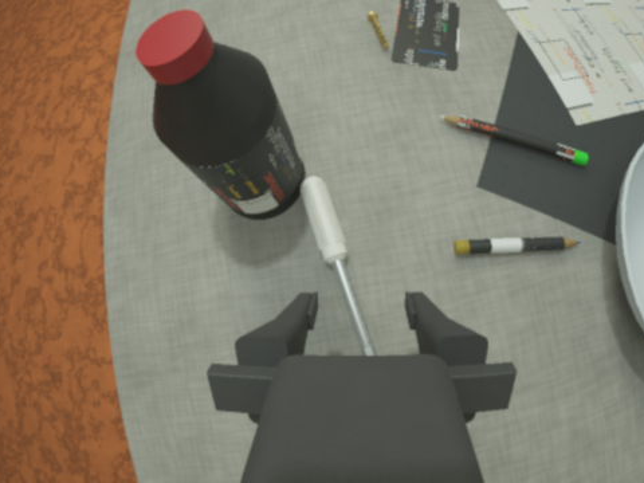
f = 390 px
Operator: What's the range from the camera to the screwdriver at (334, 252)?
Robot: 237 mm
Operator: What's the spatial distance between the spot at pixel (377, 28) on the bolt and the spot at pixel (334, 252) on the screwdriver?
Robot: 193 mm
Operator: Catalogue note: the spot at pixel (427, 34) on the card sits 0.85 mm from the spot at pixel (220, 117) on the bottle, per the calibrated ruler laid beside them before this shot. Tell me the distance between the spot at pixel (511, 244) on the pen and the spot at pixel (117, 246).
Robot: 287 mm
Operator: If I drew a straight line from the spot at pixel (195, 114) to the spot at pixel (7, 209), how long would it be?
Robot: 1662 mm
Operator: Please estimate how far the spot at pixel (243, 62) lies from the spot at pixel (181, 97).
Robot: 33 mm
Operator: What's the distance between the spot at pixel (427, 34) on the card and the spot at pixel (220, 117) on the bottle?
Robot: 0.85 mm can't be right. It looks like about 221 mm.
